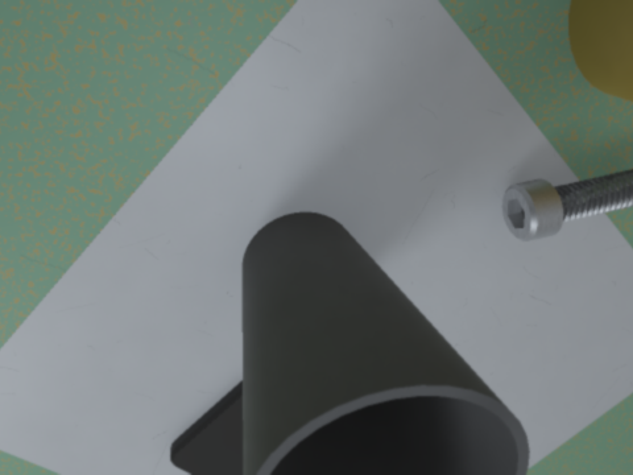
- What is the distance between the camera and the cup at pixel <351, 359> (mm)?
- About 123 millimeters.
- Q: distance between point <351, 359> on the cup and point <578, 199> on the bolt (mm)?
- About 147 millimeters.
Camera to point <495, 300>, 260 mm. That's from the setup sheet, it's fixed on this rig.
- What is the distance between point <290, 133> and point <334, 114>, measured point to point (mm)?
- About 18 millimeters.
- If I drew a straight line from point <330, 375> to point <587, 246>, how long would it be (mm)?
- About 188 millimeters.
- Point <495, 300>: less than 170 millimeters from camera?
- Nope.
